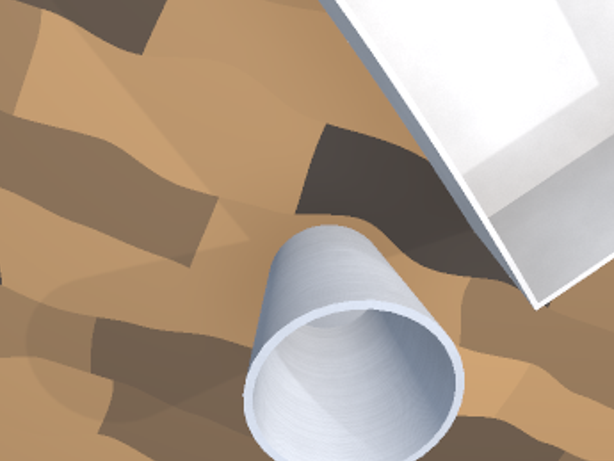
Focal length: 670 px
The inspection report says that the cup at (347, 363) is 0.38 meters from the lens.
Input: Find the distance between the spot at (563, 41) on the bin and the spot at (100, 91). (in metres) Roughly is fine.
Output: 0.26 meters
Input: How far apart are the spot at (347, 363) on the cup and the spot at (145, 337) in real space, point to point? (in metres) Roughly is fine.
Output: 0.13 meters
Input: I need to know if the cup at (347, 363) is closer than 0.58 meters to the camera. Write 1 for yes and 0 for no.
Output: 1
